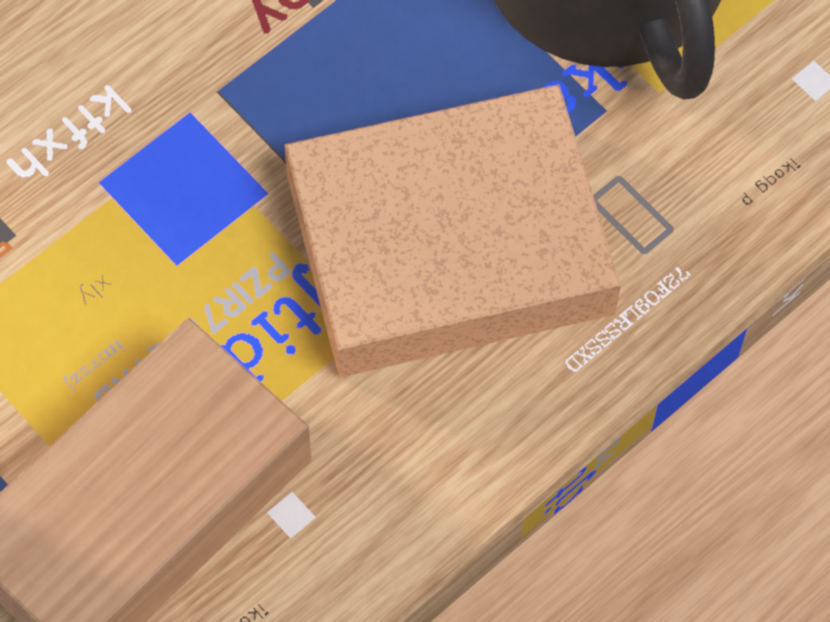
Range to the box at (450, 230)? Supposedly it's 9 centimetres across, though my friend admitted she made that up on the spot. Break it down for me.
Real size: about 9.1 cm
Edge pixels: (310, 261), (593, 196)
Size in the image = sqrt((593 - 310)^2 + (261 - 196)^2) = 290 px
Focal length: about 2760 px
Distance from the camera = focal length * real size / size in the image = 2760 * 9.1 / 290 = 86.6 cm
